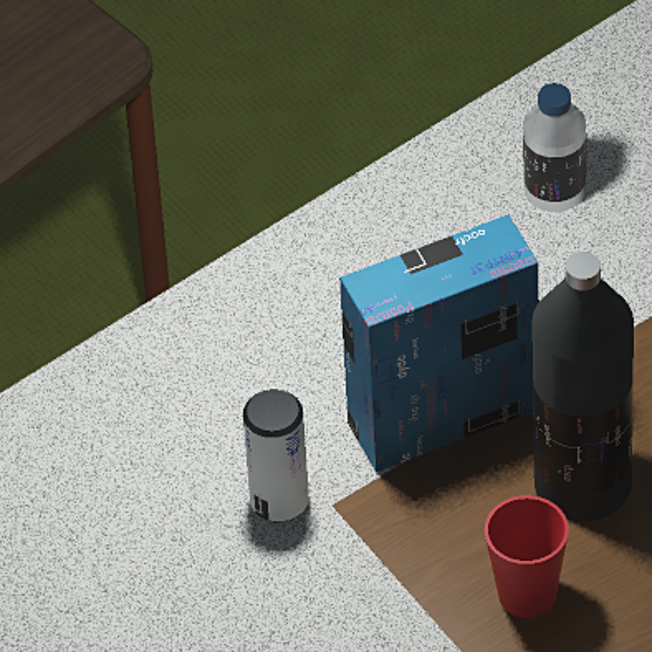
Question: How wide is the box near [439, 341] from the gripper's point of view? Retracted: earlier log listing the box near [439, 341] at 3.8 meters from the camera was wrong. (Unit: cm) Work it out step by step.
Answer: Distance from the camera ≈ 470.3 cm
Edge pixels: (346, 379), (535, 308)
Size in pixels = sqrt((535 - 346)^2 + (379 - 308)^2) = 202 px
Focal length ≈ 5300 px
Real size = distance from the camera * size in pixels / focal length = 470.3 * 202 / 5300 = 17.9 cm
